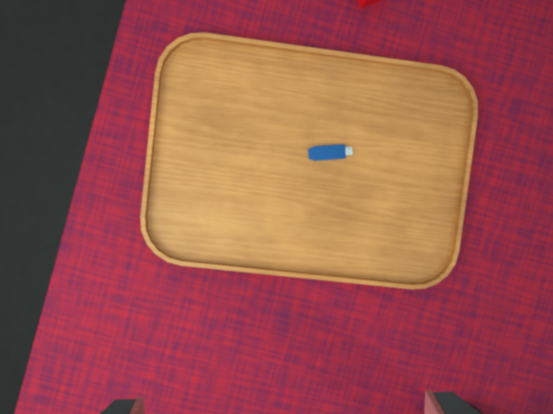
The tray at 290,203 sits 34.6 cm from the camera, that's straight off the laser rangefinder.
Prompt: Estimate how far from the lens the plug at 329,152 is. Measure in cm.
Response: about 34.1 cm

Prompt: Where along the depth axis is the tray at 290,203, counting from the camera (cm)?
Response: 34.6 cm

